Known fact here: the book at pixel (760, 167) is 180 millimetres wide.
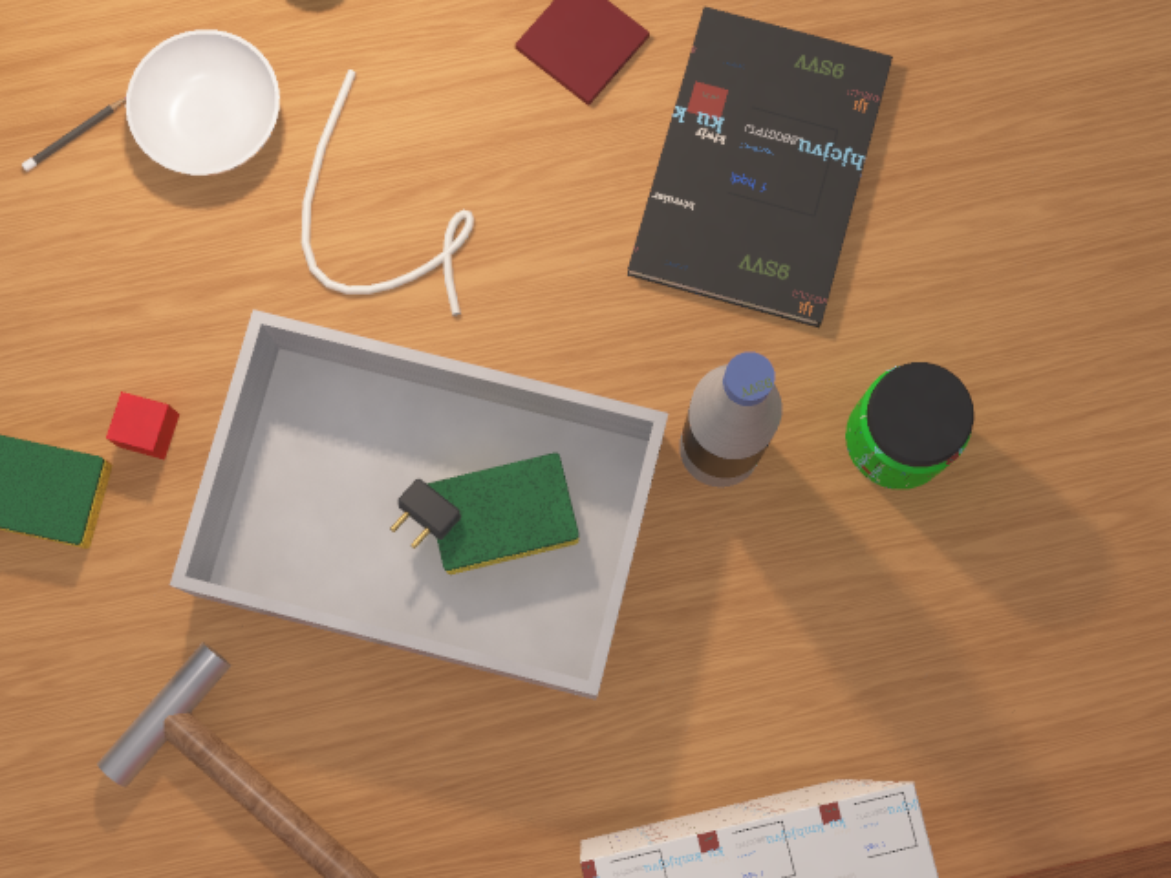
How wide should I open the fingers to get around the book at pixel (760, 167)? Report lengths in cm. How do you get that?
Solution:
Actual span = 18.0 cm (from the question)
No estimate is needed, so the answer is 18.0 cm.
